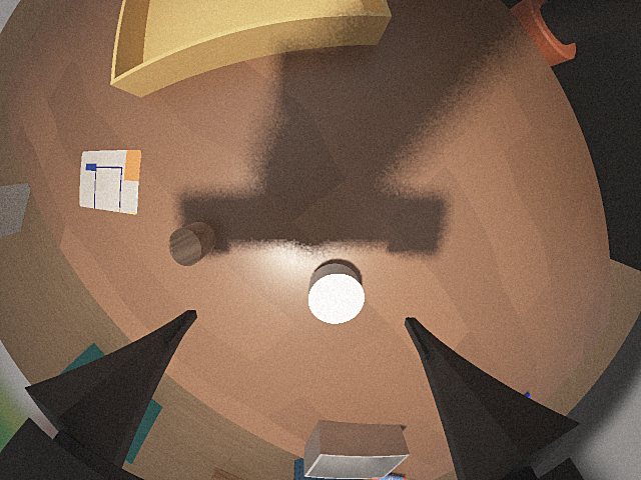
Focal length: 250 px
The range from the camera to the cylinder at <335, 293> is 16.7 centimeters.
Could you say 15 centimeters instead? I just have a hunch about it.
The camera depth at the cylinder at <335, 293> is 16.7 centimeters.
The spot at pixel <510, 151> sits 16.8 centimeters from the camera.
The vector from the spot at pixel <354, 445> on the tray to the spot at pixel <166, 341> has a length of 23 centimeters.
